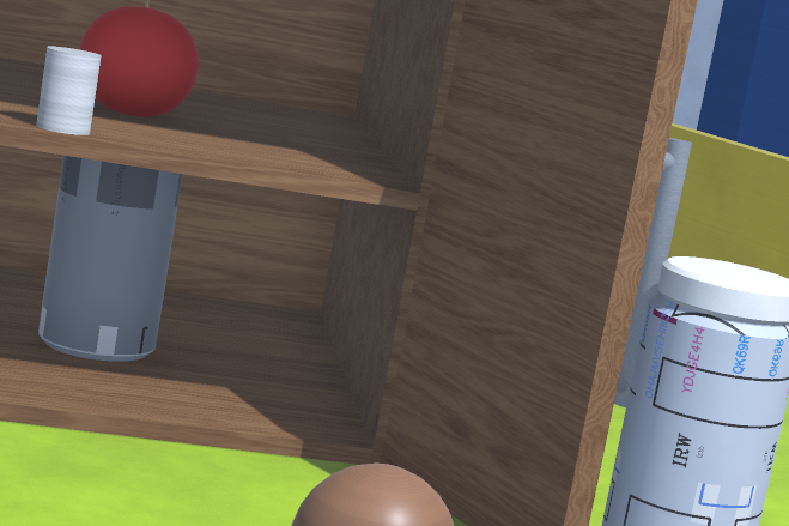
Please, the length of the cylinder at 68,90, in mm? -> 40 millimetres
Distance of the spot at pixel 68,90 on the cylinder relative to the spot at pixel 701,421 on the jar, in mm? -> 348 millimetres
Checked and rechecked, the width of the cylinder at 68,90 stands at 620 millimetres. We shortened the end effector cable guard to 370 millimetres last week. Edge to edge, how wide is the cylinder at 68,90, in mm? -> Roughly 25 millimetres. The 620 millimetres figure must have the wrong number or unit.
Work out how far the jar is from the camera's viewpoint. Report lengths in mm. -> 743 millimetres
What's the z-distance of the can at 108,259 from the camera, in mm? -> 960 millimetres
